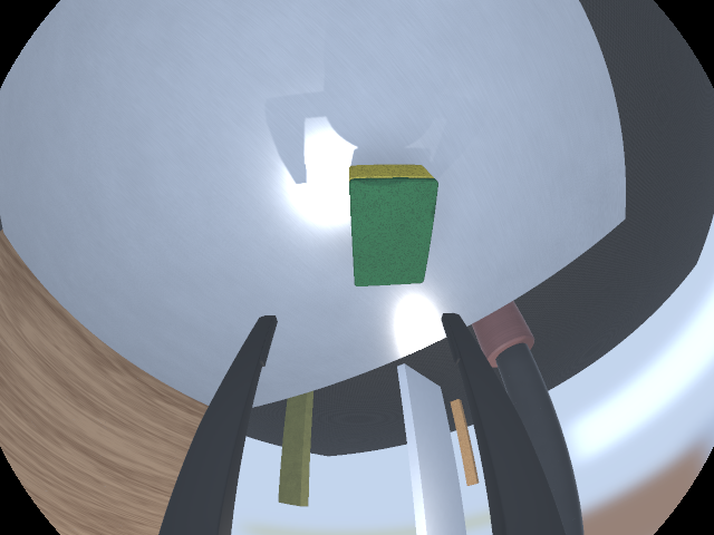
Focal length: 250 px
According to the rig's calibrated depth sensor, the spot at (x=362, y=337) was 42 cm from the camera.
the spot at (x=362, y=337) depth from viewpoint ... 42 cm
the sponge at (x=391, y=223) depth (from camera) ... 22 cm
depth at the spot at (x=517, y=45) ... 14 cm
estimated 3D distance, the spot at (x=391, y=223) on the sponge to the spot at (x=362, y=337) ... 26 cm
